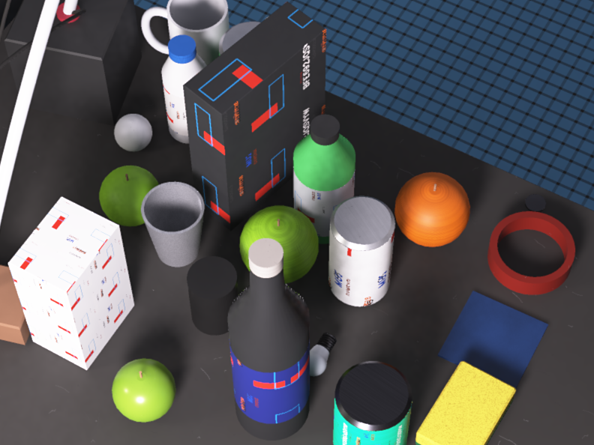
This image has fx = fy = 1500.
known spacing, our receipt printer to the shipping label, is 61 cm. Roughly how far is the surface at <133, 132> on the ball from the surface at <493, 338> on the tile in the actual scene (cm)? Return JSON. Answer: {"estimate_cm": 46}
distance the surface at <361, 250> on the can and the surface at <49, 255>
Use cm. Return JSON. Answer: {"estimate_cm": 31}
